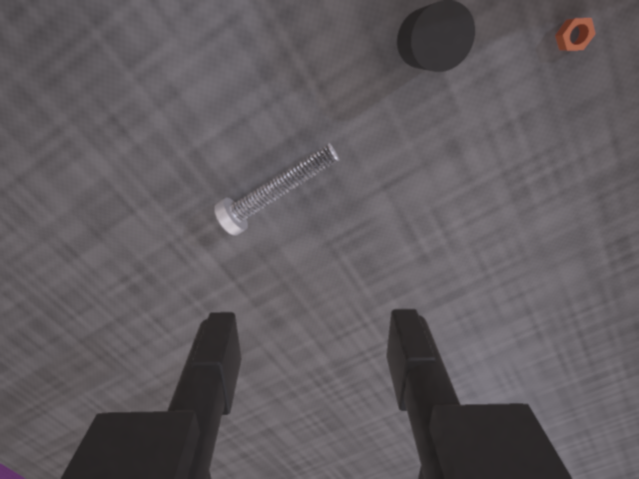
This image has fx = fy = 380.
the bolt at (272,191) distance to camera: 14.7 cm.
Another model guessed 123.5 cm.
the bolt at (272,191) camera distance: 14.7 cm.
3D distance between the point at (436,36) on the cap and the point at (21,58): 14.3 cm.
